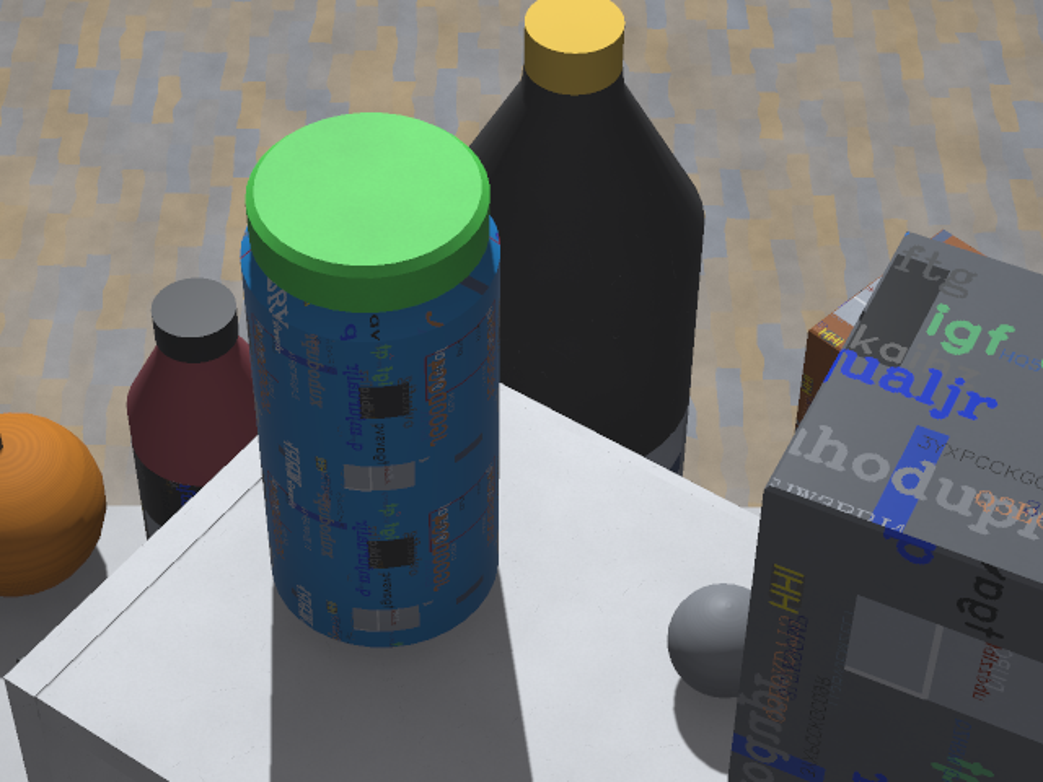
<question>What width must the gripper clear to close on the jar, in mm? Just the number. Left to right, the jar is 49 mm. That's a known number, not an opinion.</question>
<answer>49</answer>
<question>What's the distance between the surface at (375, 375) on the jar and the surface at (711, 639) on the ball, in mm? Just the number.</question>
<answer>97</answer>
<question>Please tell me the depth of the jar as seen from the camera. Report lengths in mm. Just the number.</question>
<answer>469</answer>
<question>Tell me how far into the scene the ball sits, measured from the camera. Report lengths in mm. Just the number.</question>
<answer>512</answer>
